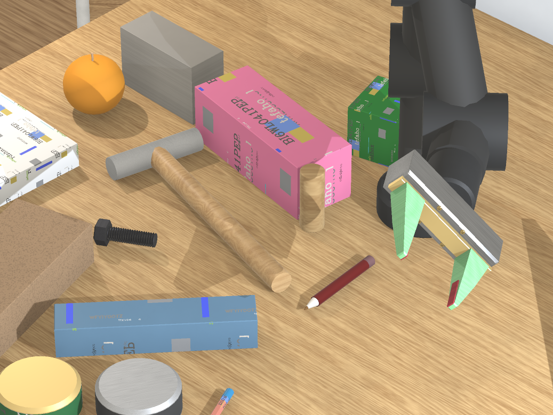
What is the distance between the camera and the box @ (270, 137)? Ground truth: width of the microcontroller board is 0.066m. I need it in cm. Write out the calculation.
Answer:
Real size ~ 10.0 cm
Opposite edges: (244, 176), (301, 106)
Apparent size = sqrt((301 - 244)**2 + (176 - 106)**2) = 90 px
Focal length ~ 2520 px
Depth = focal length * real size / apparent size = 2520 * 10.0 / 90 = 280.0 cm
